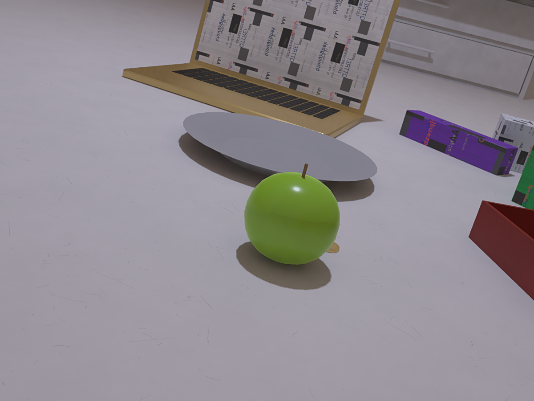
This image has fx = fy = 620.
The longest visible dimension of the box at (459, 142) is 19 cm.
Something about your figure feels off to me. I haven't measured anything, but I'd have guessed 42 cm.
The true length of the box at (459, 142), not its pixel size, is 19 cm.
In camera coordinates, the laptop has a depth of 107 cm.
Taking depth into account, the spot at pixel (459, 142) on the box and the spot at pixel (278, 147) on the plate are 35 cm apart.
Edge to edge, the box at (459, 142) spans 5 cm.
